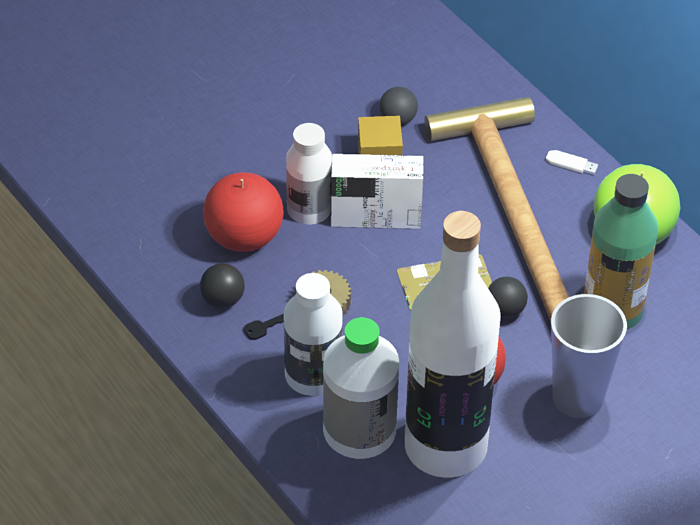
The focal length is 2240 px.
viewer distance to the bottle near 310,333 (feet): 6.6
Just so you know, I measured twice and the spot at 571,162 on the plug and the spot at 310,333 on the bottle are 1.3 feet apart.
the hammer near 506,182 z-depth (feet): 7.2
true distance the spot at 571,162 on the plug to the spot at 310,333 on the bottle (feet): 1.3
